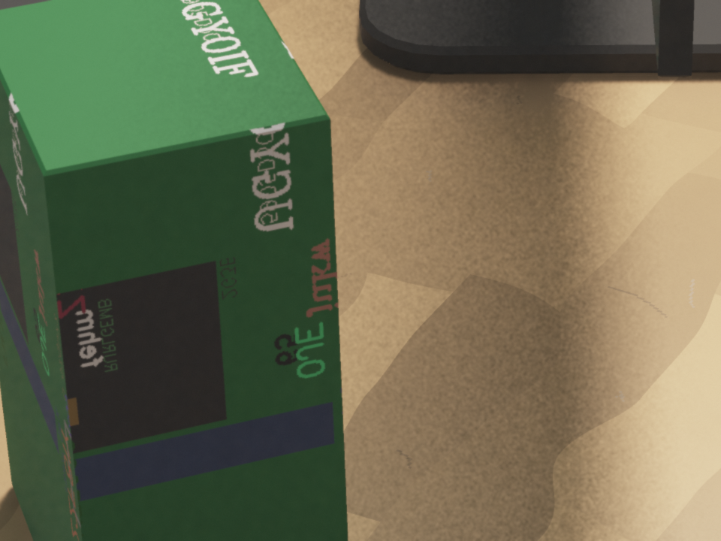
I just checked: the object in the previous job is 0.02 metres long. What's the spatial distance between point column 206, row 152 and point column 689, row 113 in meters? 0.314 metres
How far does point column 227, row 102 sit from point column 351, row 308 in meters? 0.205 metres
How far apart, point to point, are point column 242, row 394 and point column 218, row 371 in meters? 0.009 metres
